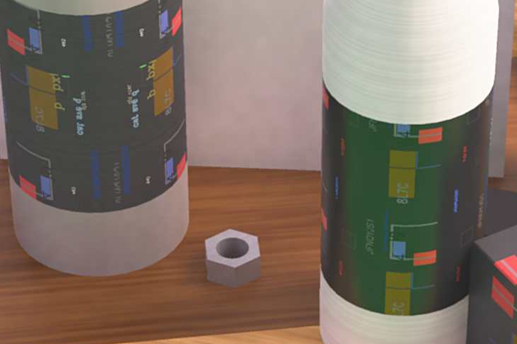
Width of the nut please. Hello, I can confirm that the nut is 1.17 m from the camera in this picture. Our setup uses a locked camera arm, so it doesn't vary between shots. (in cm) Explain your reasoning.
Distance from the camera = 117.0 cm (given)
Edge pixels: (206, 258), (259, 258)
Size in the image = 259 - 206 = 53 px
Focal length ≈ 2590 px
Actual size = distance from the camera × size in the image / focal length = 117.0 × 53 / 2590 = 2.4 cm
